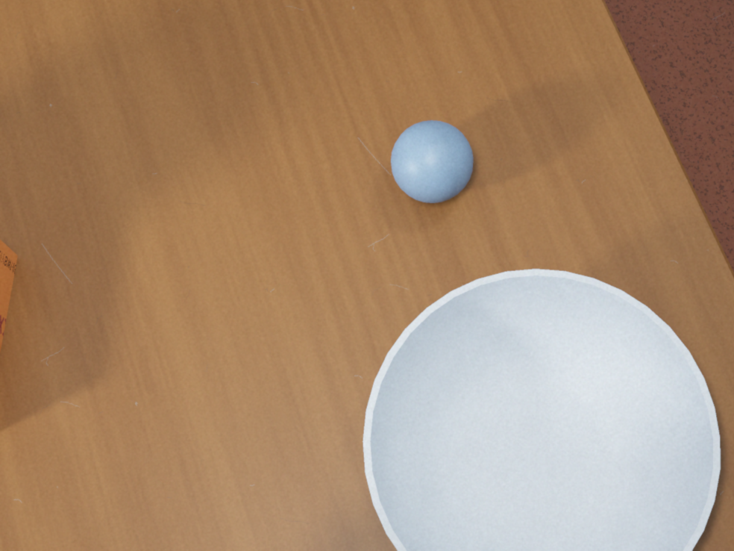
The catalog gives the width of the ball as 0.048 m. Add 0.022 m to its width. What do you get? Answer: That comes to 0.07 m.
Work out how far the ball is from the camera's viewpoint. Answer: 0.678 m from the camera.
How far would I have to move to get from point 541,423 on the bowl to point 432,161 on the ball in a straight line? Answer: Straight line: 0.162 m.
